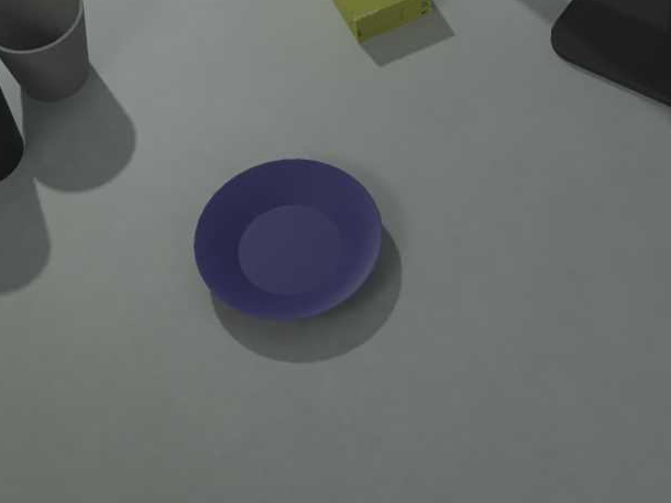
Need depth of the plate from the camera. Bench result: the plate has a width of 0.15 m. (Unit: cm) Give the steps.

Actual size = 15.0 cm, as given
Edge pixels: (198, 269), (377, 209)
Apparent size = √((377 - 198)² + (269 - 209)²) = 189 px
Focal length ≈ 1640 px
Depth = focal length × actual size / apparent size = 1640 × 15.0 / 189 = 130.2 cm
